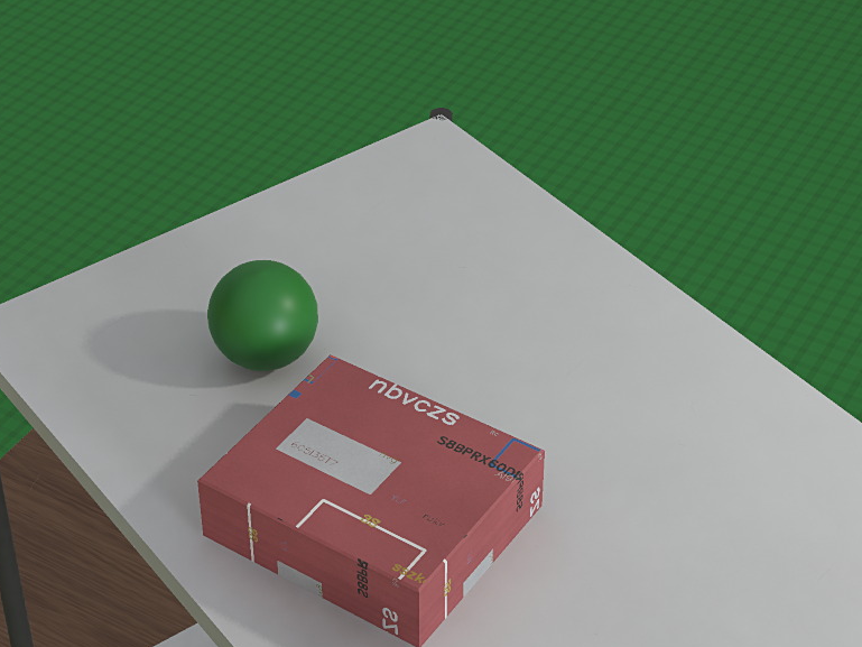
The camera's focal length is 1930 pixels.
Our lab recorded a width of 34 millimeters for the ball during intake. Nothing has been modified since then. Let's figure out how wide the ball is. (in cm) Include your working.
Real span = 3.4 cm (as stated)
So the width is 3.4 cm.
